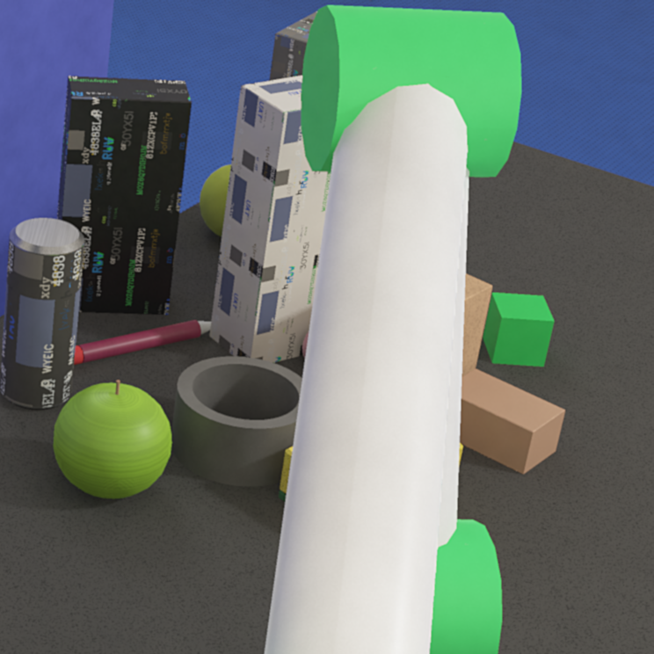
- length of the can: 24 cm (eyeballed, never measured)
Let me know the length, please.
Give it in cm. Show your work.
Distance from the camera ≈ 135.4 cm
Opposite edges: (35, 410), (48, 218)
Size in pixels = √((48 − 35)² + (410 − 218)²) = 192 px
Focal length ≈ 1890 px
True size = distance from the camera × size in pixels / focal length = 135.4 × 192 / 1890 = 13.8 cm
